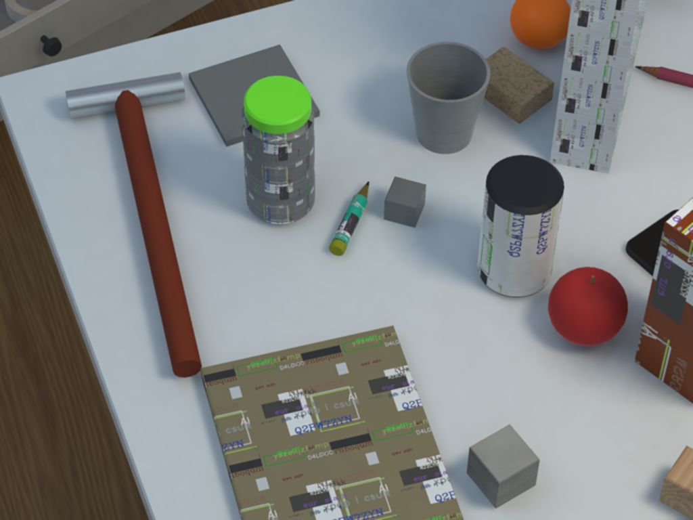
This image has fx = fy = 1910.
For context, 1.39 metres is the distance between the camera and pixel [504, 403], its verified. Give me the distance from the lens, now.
1.39 metres, as you mentioned.
